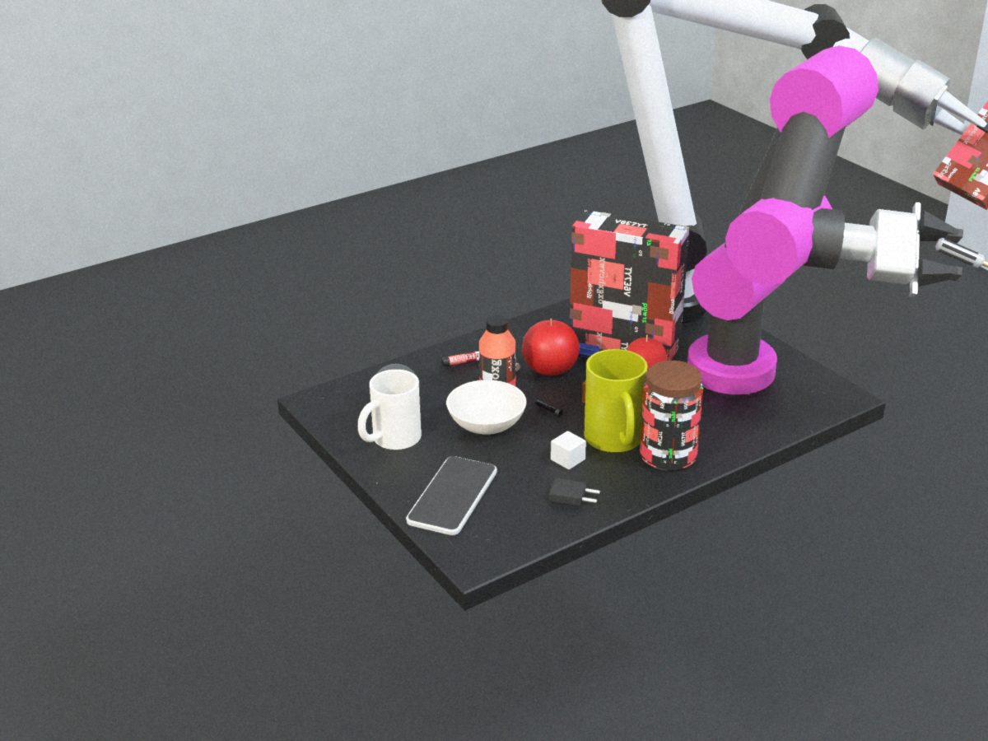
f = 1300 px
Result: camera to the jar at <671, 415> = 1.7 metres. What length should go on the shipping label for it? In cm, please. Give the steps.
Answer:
Distance from the camera = 170.0 cm (your figure)
Endpoints: (667, 469), (674, 361)
Size in pixels = √((674 - 667)² + (469 - 361)²) = 108 px
Real size = distance from the camera · size in pixels / focal length = 170.0 · 108 / 1300 = 14.1 cm
